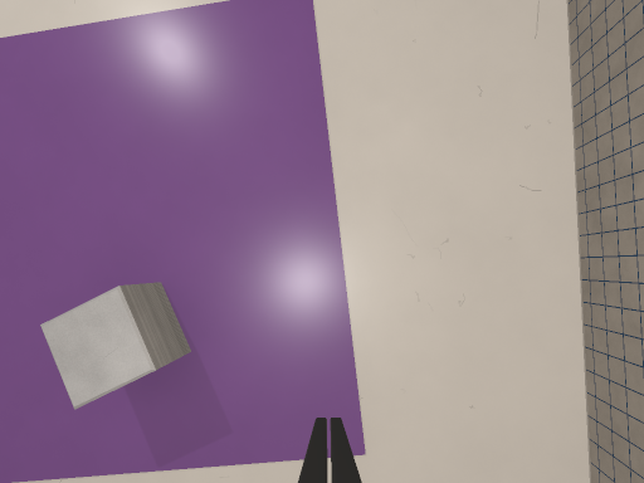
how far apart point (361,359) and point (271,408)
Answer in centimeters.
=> 6.6 centimetres
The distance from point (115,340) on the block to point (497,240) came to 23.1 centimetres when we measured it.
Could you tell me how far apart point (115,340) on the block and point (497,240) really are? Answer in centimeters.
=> 23.1 centimetres
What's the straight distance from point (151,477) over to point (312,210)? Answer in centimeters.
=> 20.3 centimetres
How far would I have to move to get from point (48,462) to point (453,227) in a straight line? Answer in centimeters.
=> 30.7 centimetres
